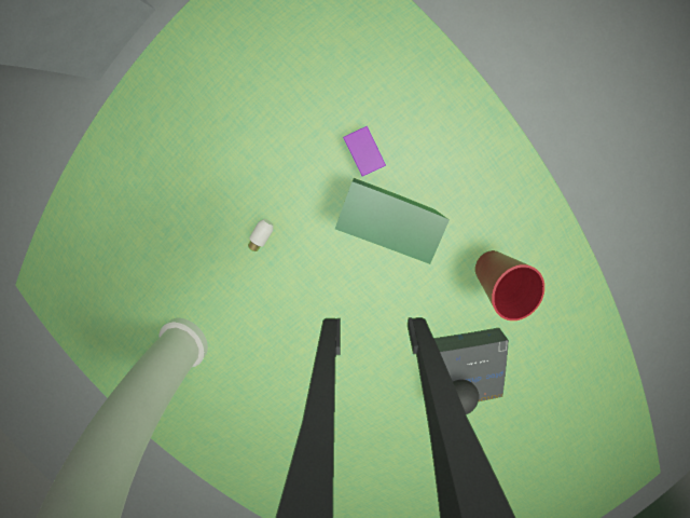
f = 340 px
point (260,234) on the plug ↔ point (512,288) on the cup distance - 361 millimeters
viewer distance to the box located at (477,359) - 479 millimeters
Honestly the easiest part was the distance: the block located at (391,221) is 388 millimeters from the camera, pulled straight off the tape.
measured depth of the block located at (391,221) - 388 millimeters
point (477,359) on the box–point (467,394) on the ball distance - 60 millimeters
